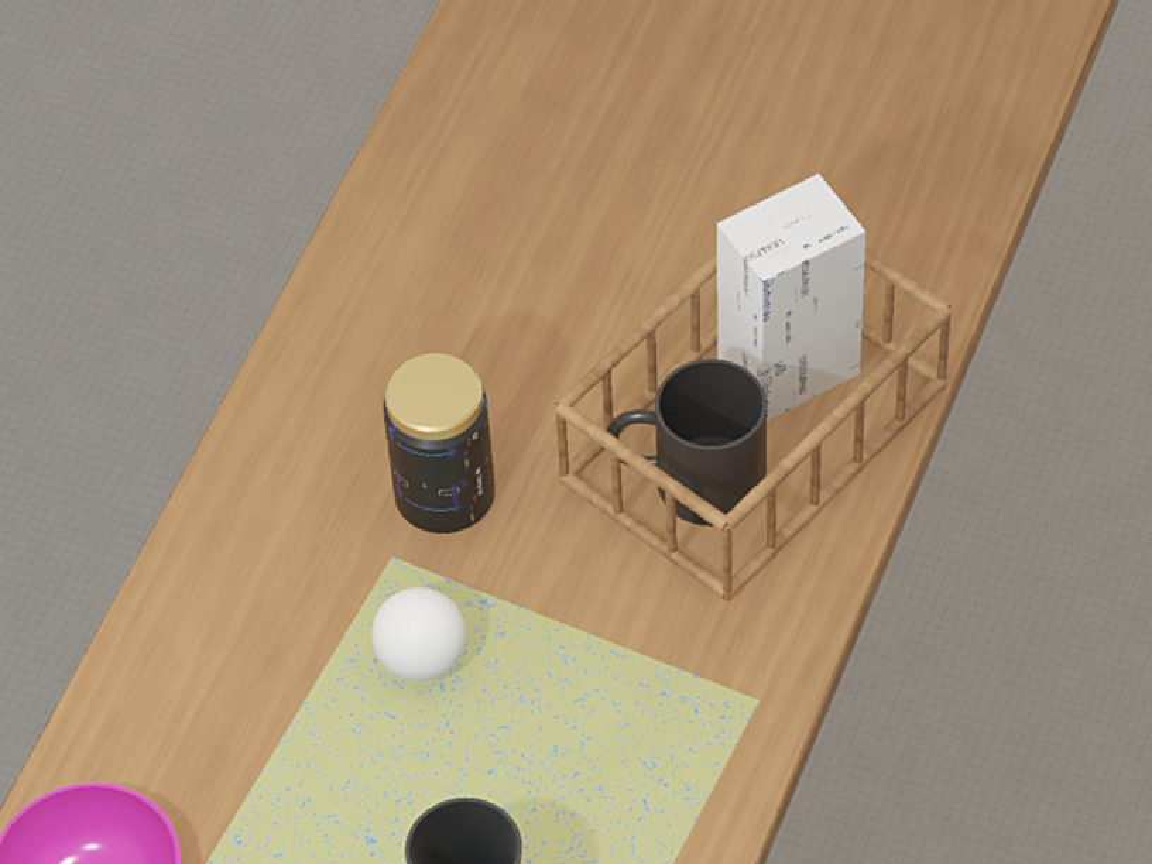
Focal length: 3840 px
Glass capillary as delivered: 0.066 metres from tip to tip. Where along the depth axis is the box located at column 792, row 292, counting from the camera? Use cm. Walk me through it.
Actual size ≈ 10.5 cm
Edges: (717, 297), (861, 297)
Size in the image = 861 − 717 = 144 px
Depth = focal length × actual size / size in the image = 3840 × 10.5 / 144 = 280.0 cm
